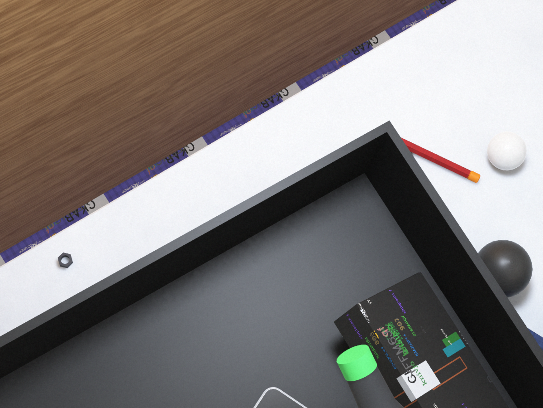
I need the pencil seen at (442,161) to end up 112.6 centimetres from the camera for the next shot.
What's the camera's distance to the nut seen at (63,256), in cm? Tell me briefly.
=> I'd say 106.1 centimetres.
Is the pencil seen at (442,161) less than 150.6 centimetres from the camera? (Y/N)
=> Y
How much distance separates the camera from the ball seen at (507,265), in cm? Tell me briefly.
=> That's 104.8 centimetres.
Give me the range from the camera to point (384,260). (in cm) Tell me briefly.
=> The camera is 109.3 centimetres from point (384,260).
